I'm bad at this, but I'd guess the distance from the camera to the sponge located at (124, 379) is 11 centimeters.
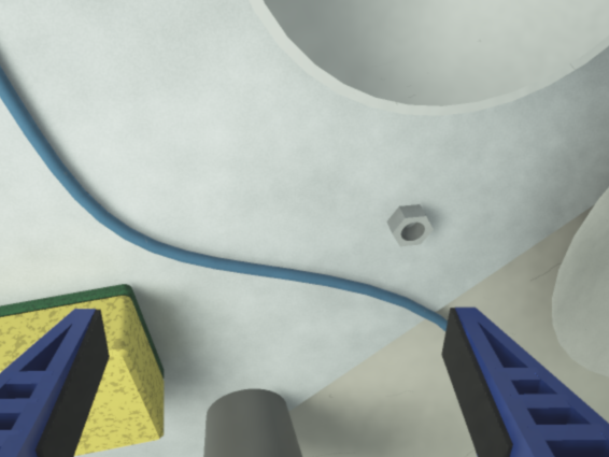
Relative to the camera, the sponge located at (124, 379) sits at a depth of 23.4 centimeters.
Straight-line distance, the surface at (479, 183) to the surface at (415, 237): 3.5 centimeters.
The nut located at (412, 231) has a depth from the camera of 25.8 centimeters.
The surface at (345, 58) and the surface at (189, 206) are 9.7 centimeters apart.
